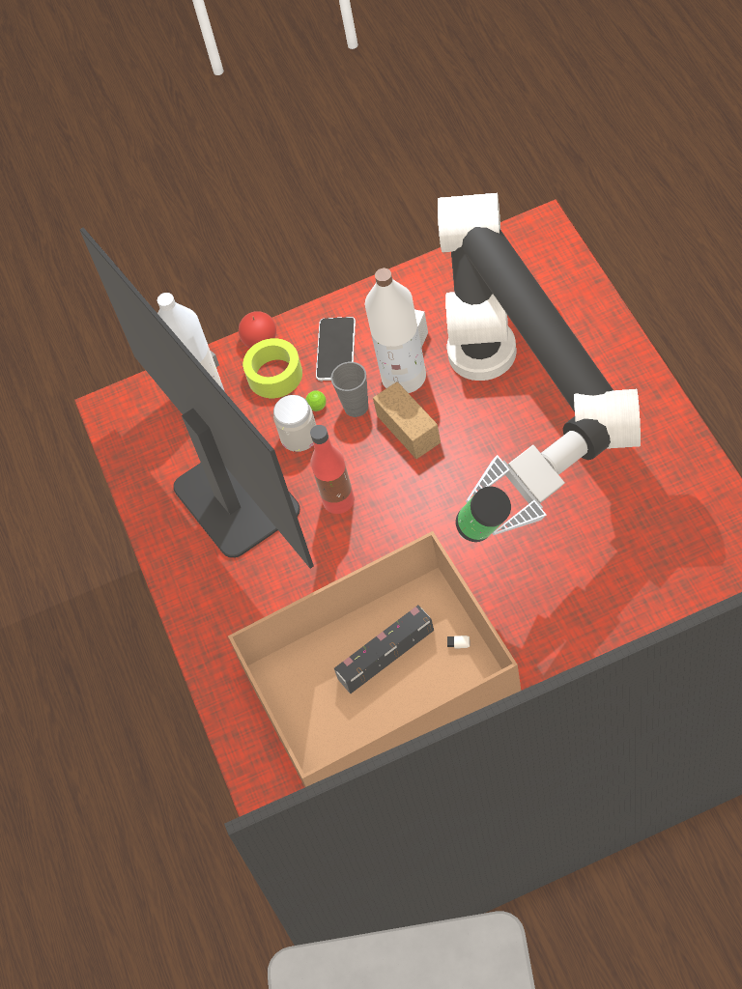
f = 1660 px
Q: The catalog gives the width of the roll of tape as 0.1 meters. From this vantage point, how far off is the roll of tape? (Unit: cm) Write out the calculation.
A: Physical span = 10.0 cm (as stated)
Edge pixels: (246, 377), (298, 359)
Span in the image = sqrt((298 - 246)^2 + (377 - 359)^2) = 55 px
Depth = focal length * physical span / span in the image = 1660 * 10.0 / 55 = 301.8 cm
